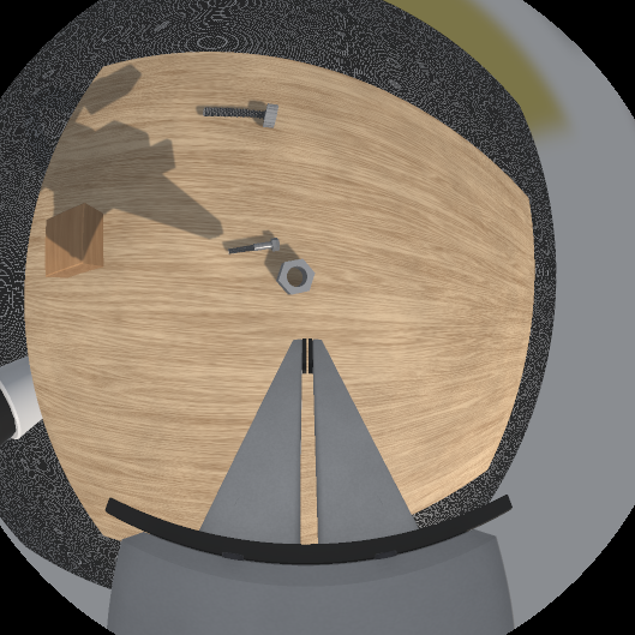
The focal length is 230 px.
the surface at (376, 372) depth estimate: 9 inches
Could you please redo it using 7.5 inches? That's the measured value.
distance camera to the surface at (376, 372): 7.5 inches
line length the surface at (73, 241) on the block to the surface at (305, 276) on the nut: 6.2 inches
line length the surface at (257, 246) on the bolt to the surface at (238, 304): 1.6 inches
